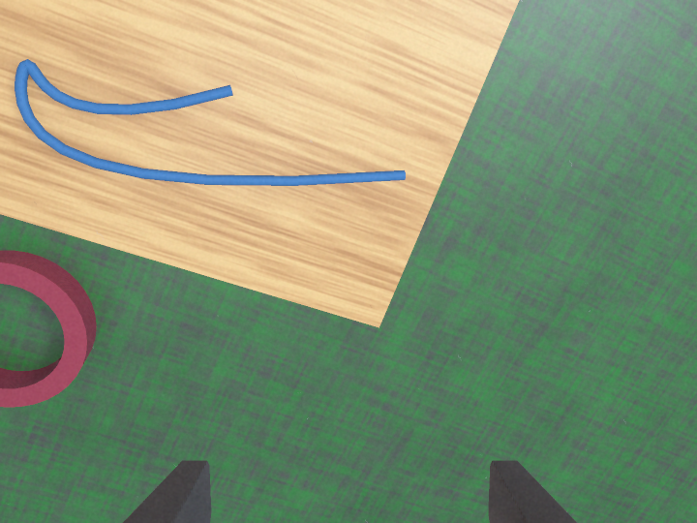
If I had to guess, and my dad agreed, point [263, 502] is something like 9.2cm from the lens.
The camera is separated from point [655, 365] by 49.6cm.
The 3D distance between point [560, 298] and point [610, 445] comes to 15.4cm.
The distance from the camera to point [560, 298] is 46.2cm.
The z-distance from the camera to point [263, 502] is 48.7cm.
